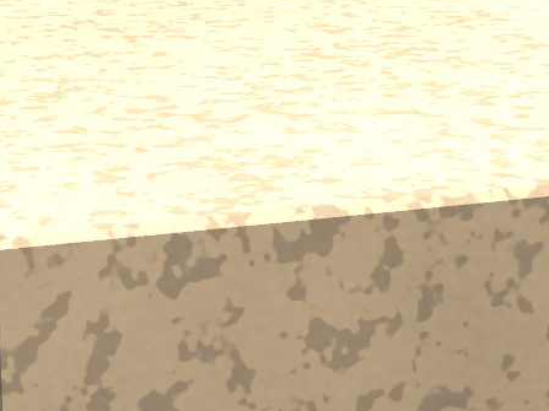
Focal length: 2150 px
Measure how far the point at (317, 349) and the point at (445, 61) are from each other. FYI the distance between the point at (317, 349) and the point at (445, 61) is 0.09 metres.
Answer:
It comes to 0.09 metres.
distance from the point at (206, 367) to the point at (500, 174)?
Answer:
Straight line: 0.039 metres.
